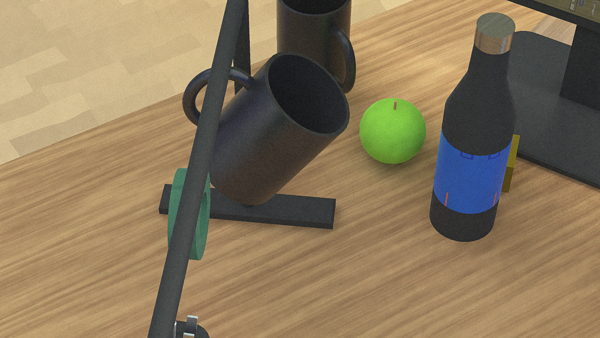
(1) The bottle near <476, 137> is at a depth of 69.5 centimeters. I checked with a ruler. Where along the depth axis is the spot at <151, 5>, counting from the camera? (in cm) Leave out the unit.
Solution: 186
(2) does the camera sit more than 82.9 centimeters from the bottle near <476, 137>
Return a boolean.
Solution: False
